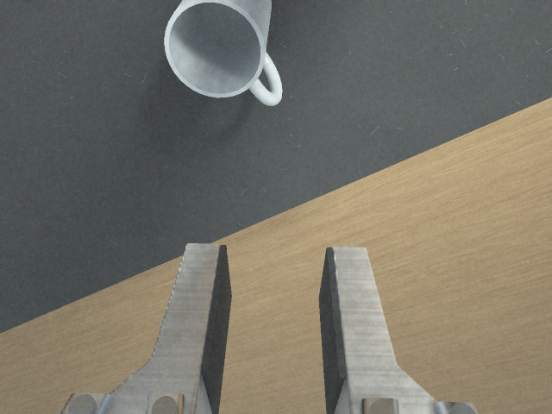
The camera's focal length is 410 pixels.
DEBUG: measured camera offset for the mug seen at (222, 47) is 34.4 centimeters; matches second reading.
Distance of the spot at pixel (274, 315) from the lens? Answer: 233.4 centimeters
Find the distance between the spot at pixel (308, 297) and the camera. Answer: 220.2 centimeters
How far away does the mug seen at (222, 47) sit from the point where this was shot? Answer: 34.4 centimeters
